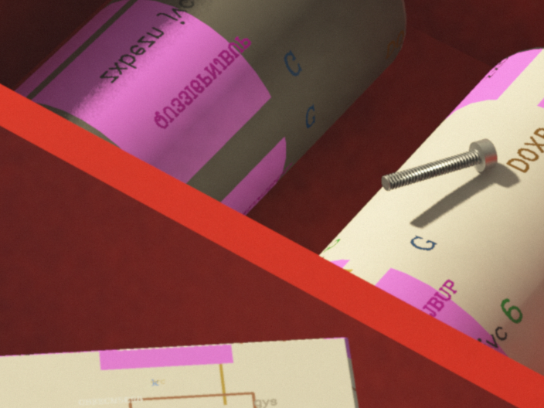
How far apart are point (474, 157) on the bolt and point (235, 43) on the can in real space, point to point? About 8.1 cm.
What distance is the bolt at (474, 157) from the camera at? About 75 cm.
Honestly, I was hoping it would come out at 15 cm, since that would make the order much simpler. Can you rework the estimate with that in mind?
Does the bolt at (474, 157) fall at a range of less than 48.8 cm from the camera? No.
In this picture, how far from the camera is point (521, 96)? About 77.5 cm.
